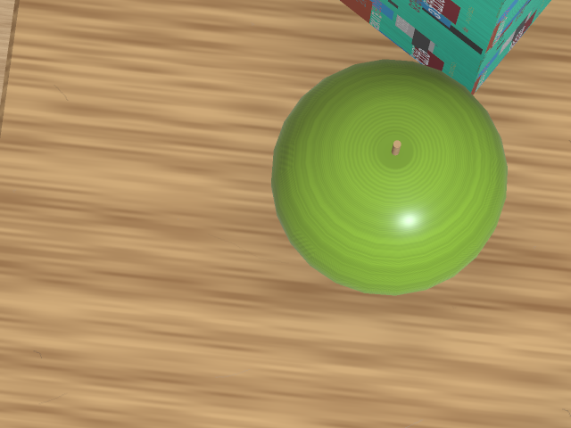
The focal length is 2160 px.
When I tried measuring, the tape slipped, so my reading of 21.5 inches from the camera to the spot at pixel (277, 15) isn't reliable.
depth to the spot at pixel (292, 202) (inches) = 28.1
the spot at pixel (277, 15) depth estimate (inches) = 30.9
